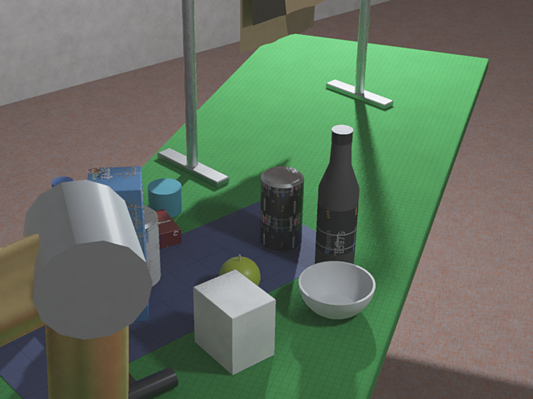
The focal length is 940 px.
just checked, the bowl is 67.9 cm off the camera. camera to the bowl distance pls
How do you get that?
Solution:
Distance = 67.9 cm (as stated)
So the depth is 67.9 cm.
